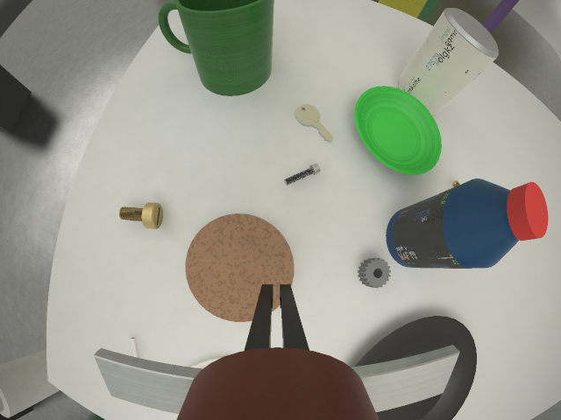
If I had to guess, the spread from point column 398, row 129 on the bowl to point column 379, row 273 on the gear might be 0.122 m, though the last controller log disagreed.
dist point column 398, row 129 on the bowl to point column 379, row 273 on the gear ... 0.15 m
